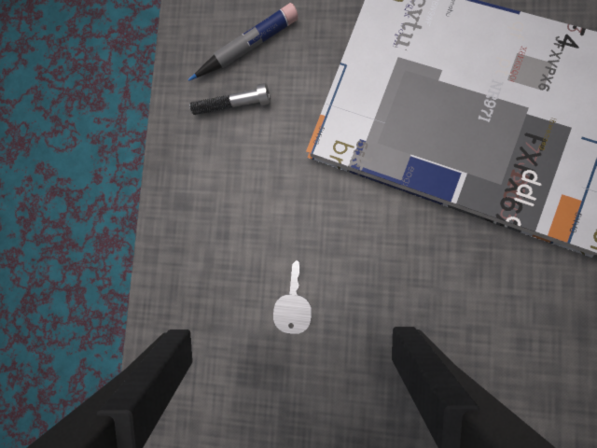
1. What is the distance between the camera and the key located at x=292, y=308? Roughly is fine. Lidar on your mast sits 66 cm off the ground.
22 cm.
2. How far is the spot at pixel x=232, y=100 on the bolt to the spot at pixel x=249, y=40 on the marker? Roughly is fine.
5 cm.
